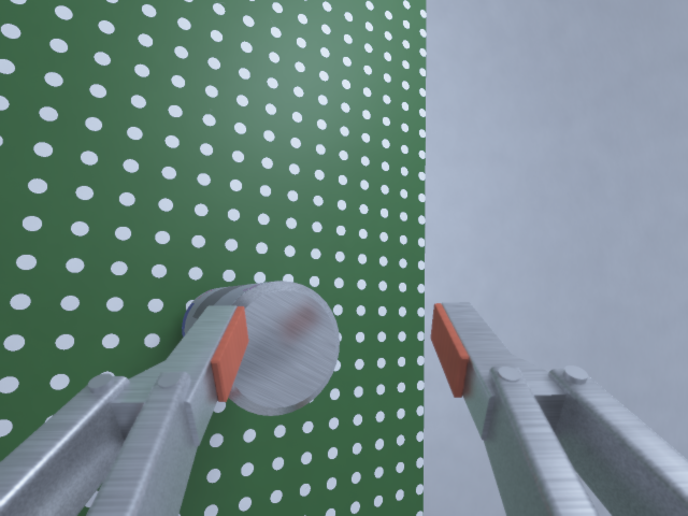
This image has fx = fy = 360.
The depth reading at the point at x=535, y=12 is 213.2 cm.
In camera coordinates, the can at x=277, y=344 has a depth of 13.9 cm.
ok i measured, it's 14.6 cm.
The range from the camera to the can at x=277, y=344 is 14.6 cm.
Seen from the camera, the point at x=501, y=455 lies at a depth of 7.7 cm.
